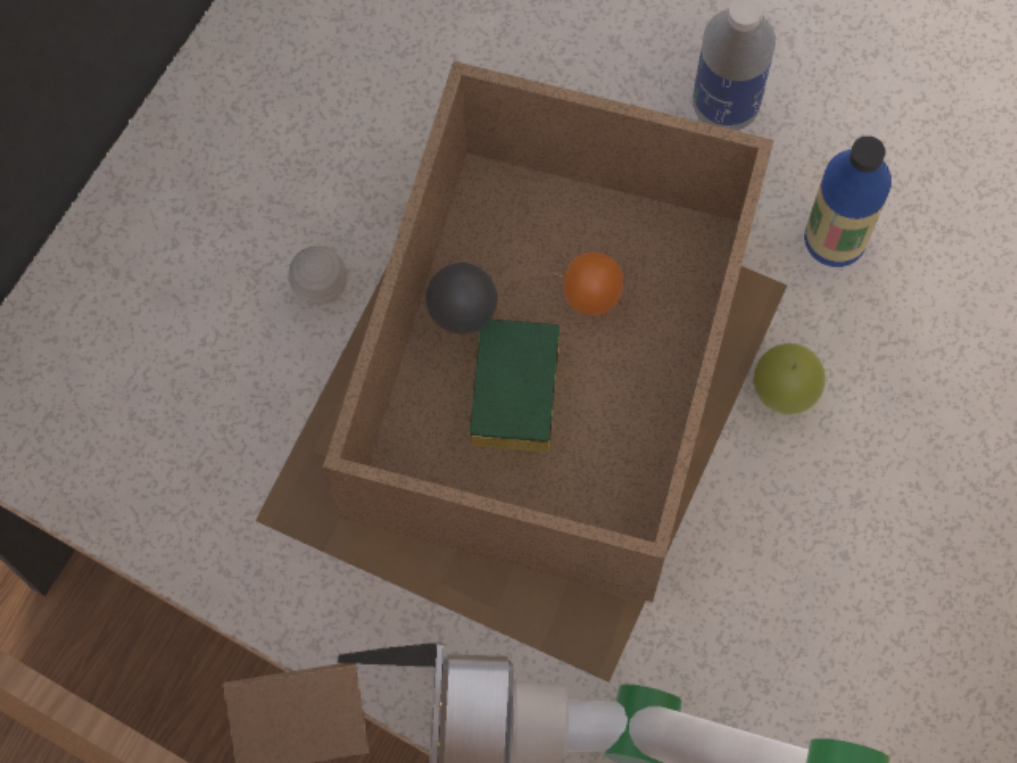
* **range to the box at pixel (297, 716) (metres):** 1.68
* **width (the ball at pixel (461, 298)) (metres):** 0.06
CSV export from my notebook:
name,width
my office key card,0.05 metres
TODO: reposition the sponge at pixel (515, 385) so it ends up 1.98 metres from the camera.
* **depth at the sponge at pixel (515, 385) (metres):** 1.86
